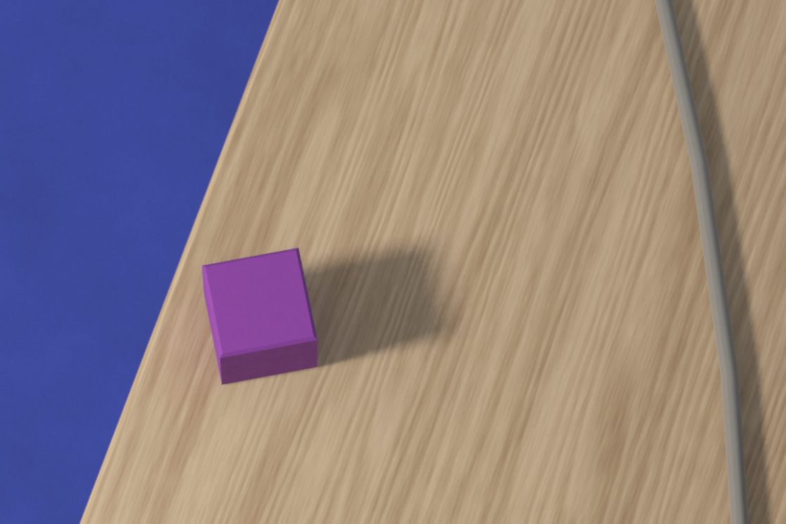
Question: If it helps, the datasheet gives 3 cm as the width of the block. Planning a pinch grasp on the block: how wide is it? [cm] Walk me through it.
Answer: Real span = 3.0 cm (from the question)
So the width is 3.0 cm.
